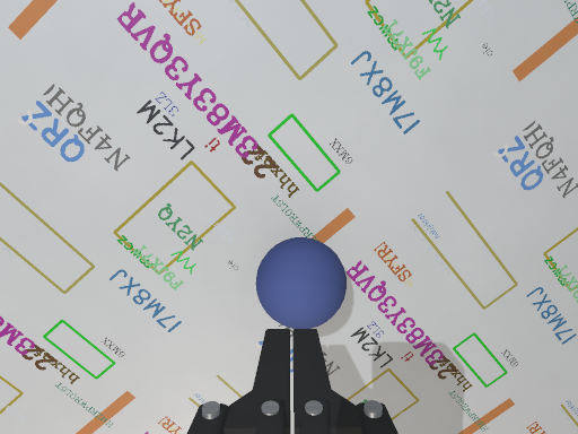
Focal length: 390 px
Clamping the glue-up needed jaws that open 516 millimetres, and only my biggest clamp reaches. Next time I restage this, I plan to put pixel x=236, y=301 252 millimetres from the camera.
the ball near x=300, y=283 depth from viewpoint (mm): 165
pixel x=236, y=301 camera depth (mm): 210
